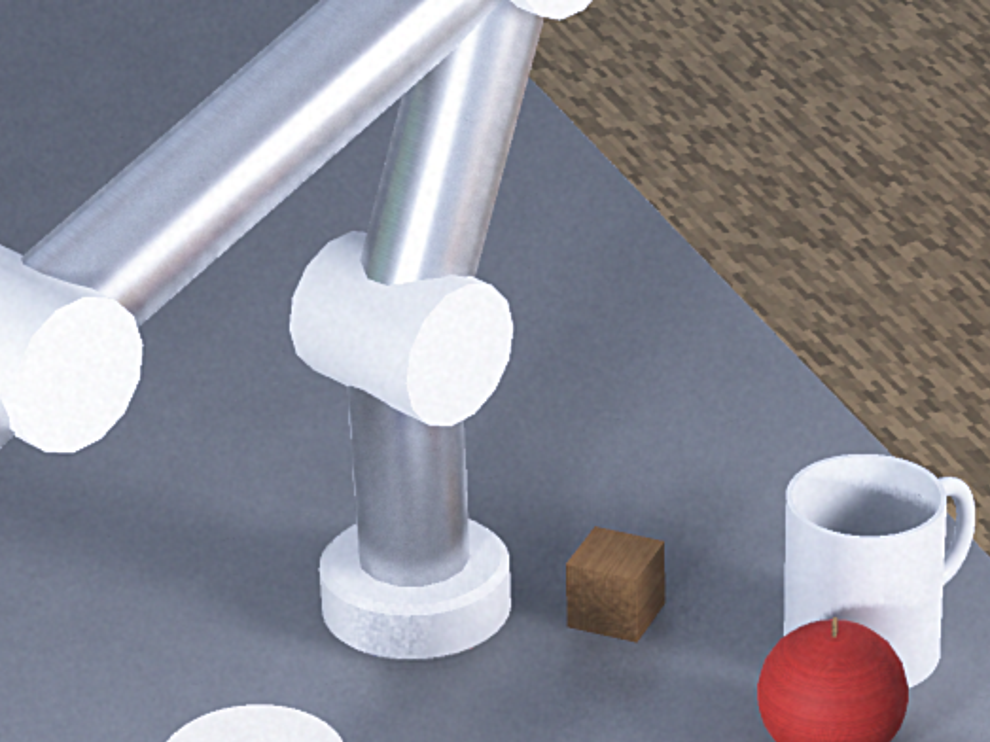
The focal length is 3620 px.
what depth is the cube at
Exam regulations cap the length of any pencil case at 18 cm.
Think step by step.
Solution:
Physical size: about 5.2 cm
Edge pixels: (566, 573), (662, 594)
Size in the image = sqrt((662 - 566)^2 + (594 - 573)^2) = 98 px
Distance = focal length * physical size / size in the image = 3620 * 5.2 / 98 = 192.1 cm
